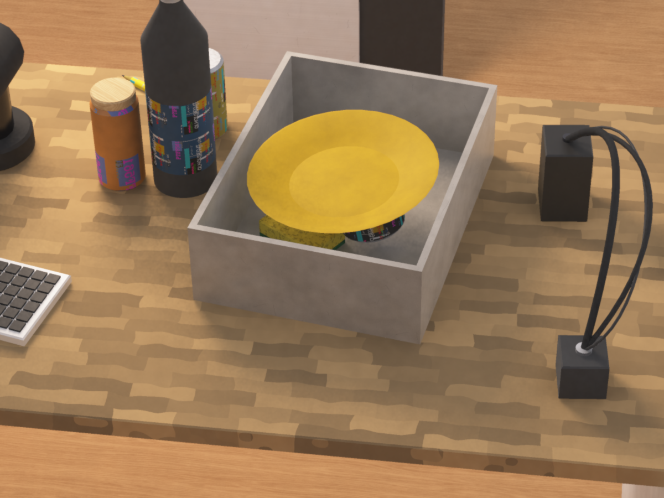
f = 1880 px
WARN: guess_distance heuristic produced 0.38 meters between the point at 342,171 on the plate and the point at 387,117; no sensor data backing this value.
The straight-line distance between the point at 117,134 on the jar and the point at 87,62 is 1.77 meters.
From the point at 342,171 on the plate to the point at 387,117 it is 0.11 meters.
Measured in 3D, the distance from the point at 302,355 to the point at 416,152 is 0.32 meters.
